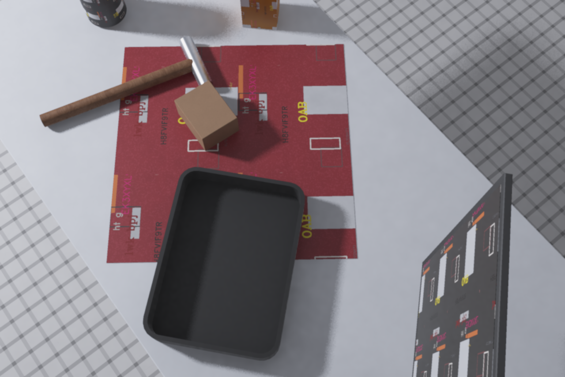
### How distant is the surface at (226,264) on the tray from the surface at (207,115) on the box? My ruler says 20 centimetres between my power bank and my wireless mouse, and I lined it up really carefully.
roughly 26.9 centimetres

